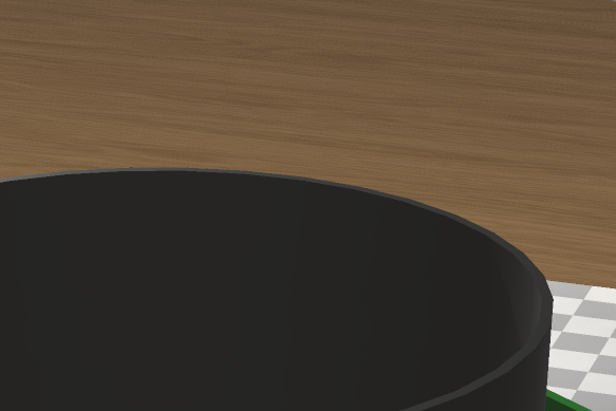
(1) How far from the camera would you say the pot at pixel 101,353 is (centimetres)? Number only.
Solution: 82.6
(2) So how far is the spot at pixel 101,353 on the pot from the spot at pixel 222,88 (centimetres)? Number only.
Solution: 384.5
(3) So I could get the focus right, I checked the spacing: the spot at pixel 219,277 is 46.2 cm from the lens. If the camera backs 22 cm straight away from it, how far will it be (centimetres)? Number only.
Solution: 68.2
